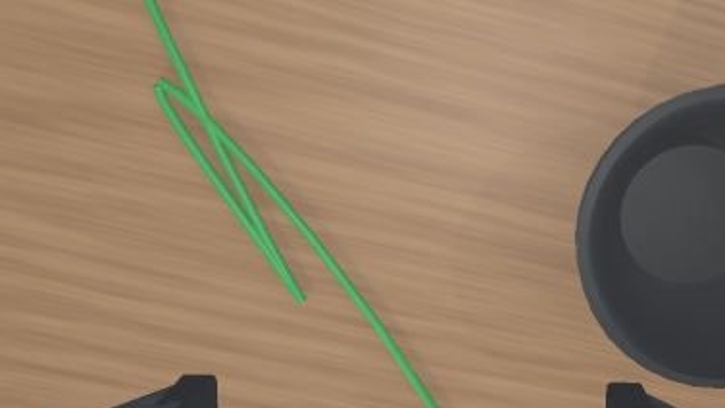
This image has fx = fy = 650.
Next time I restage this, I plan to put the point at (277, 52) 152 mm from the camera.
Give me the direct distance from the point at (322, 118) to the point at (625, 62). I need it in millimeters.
102 mm

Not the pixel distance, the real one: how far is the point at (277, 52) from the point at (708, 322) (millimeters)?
167 mm

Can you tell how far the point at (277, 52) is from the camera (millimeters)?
212 mm

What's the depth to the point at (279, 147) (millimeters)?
219 mm

